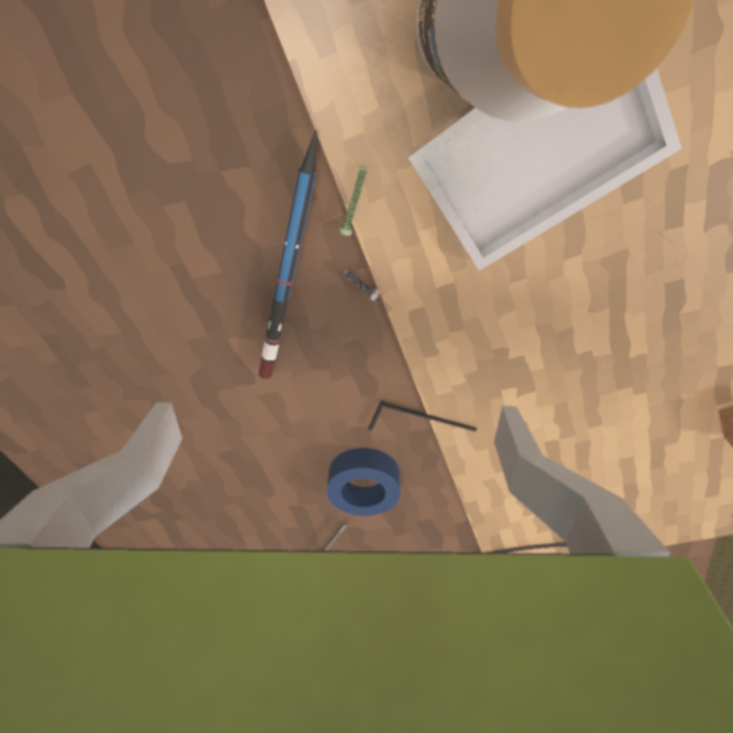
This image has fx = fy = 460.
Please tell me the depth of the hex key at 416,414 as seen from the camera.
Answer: 303 mm.
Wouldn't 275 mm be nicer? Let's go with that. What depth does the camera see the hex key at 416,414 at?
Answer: 303 mm.
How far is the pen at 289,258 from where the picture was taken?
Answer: 235 mm.
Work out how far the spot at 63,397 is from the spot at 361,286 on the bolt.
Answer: 219 mm.
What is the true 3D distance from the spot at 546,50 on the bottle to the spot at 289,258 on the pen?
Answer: 169 mm.
